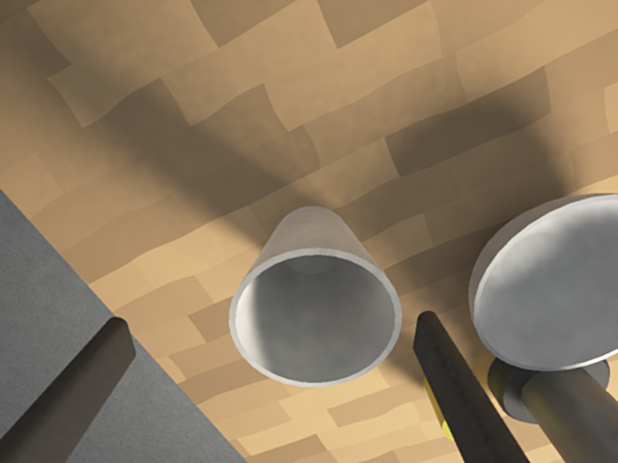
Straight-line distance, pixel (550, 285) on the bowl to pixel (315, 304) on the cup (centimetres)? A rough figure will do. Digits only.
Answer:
18
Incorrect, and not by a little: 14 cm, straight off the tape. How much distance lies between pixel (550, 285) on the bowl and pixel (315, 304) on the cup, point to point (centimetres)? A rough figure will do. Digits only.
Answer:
14
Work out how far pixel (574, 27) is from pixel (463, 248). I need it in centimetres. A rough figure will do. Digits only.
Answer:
11
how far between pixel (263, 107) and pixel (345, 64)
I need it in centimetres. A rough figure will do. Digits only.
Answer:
4
